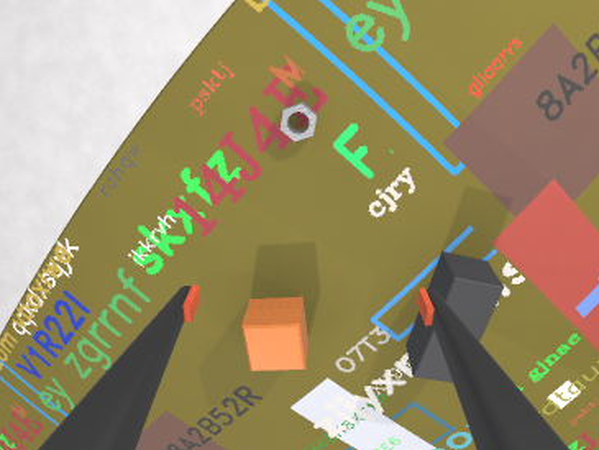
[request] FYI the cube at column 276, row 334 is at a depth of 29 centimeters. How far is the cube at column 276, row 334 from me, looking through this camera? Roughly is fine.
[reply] 29 centimeters
